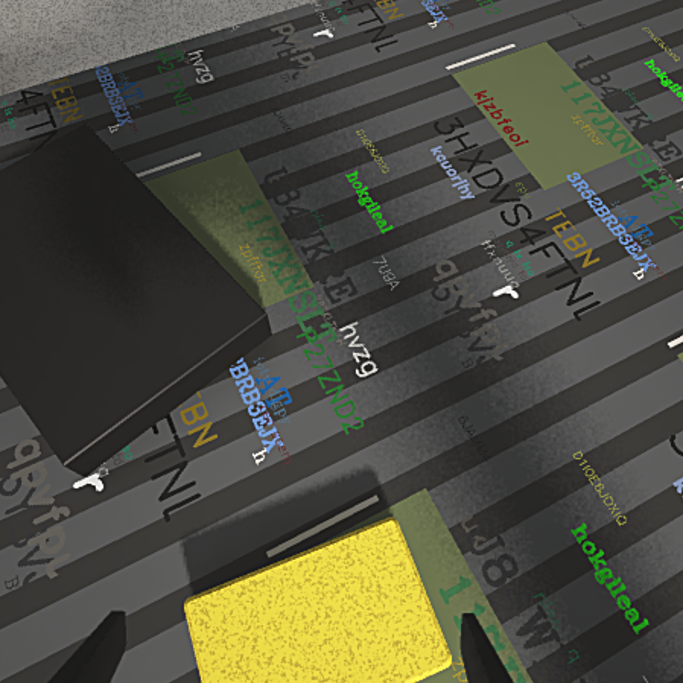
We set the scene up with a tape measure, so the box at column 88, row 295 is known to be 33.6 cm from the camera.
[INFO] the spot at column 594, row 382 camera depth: 34.5 cm
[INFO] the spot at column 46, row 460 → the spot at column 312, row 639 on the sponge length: 17.6 cm
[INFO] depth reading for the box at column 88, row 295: 33.6 cm
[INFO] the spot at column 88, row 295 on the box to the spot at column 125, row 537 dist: 13.5 cm
